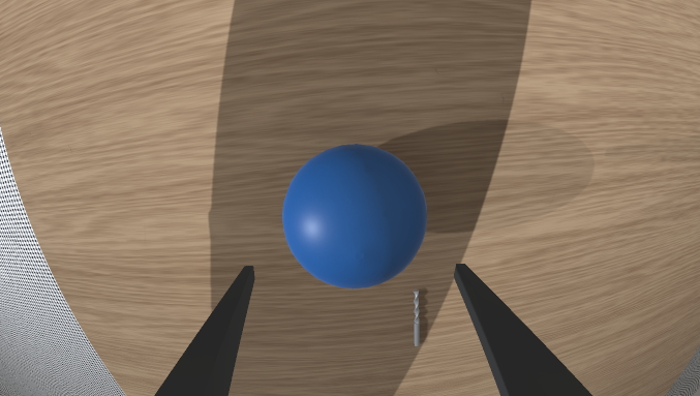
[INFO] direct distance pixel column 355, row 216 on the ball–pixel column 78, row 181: 19.1 centimetres.
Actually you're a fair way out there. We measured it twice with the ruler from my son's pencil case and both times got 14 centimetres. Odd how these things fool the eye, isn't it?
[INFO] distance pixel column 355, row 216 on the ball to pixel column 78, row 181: 14 centimetres.
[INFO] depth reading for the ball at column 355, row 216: 9.3 centimetres.
